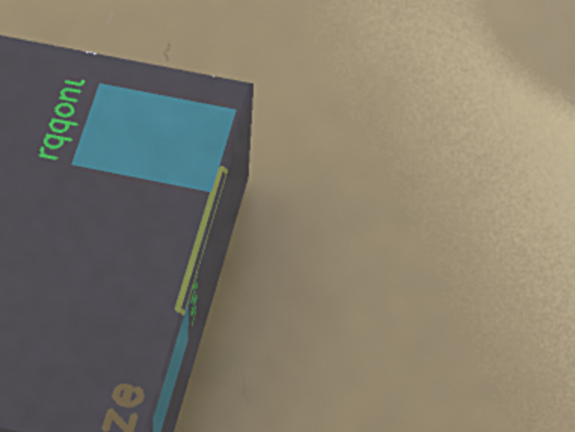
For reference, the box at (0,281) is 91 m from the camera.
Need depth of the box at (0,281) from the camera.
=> I think there's been a mix-up: it looks like 0.529 m, not 91 m.
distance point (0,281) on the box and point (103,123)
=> Roughly 0.043 m in a straight line.
